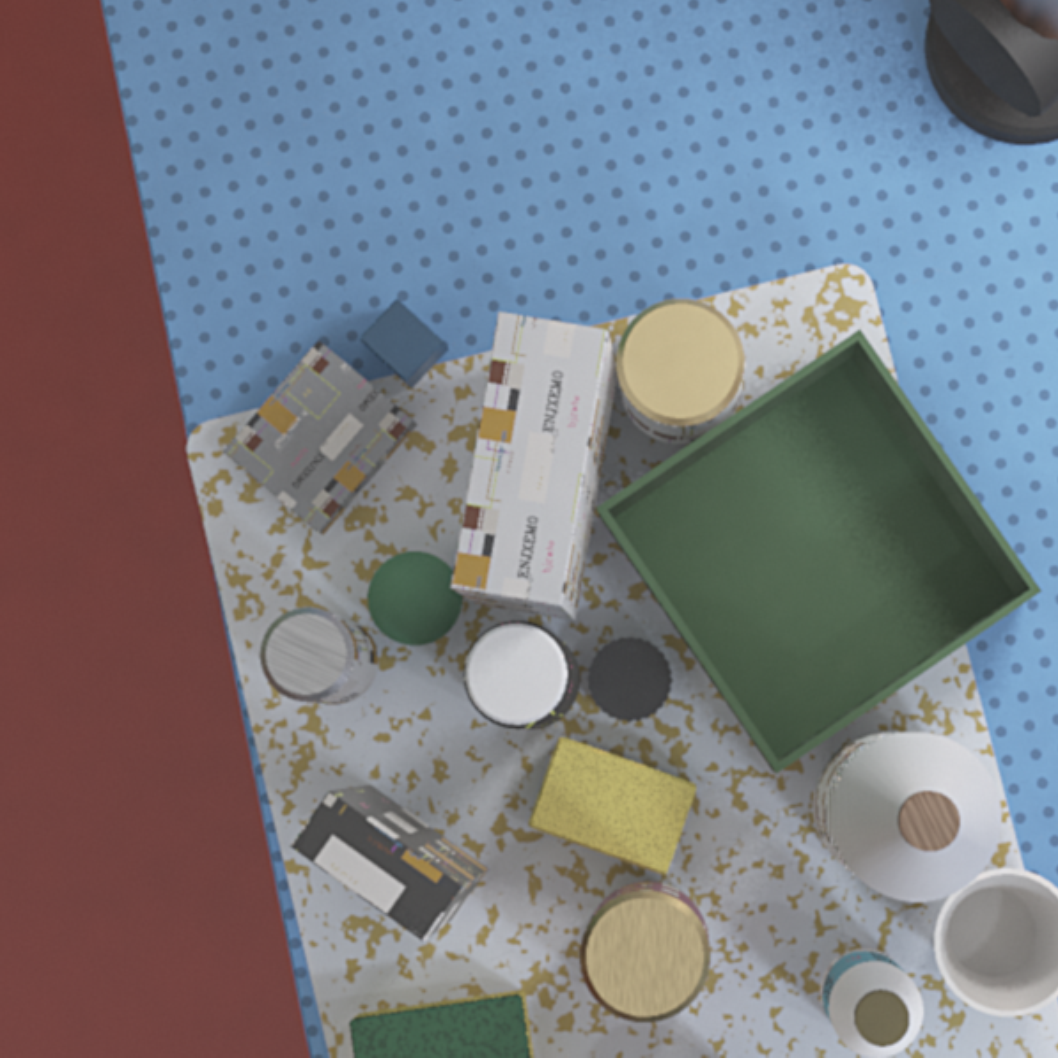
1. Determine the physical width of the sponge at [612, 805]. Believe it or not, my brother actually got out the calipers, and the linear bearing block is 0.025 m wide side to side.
Looks like 0.06 m.
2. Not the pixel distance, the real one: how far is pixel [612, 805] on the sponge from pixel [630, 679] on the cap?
I'd say 0.08 m.
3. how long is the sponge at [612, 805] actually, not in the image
It's about 0.09 m long.
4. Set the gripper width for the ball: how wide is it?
It's about 0.06 m across.
